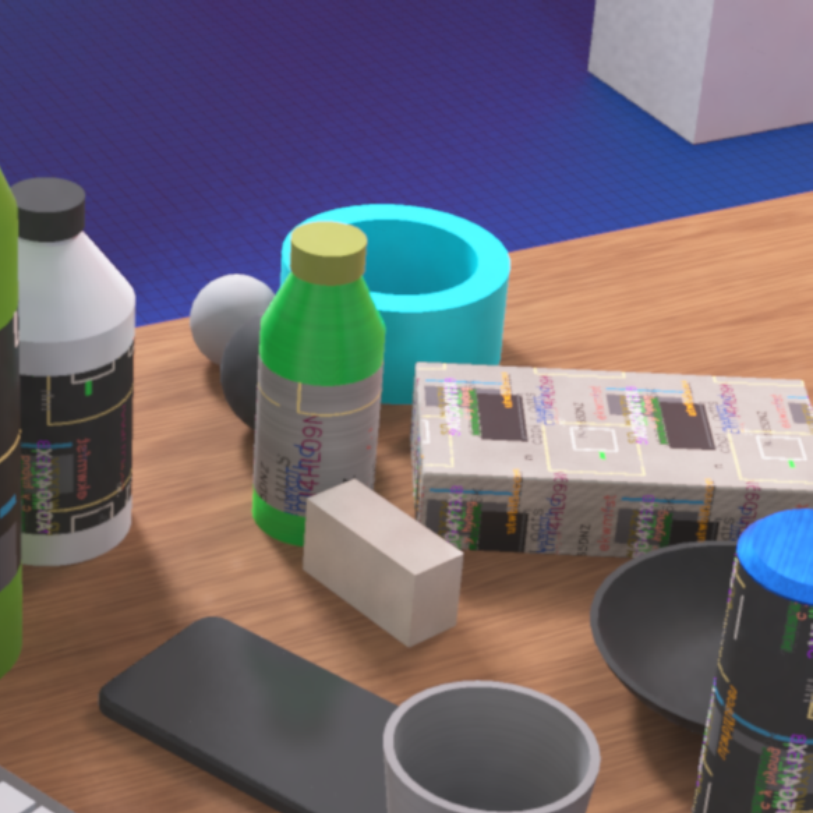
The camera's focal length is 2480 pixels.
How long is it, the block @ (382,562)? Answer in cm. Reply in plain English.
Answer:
Along its longest axis, the block @ (382,562) measures 7.3 cm.
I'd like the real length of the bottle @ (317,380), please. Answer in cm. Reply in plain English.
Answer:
Along its longest axis, the bottle @ (317,380) measures 11.2 cm.
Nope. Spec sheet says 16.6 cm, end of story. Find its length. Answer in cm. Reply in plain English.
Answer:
The longest visible dimension of the bottle @ (317,380) is 16.6 cm.
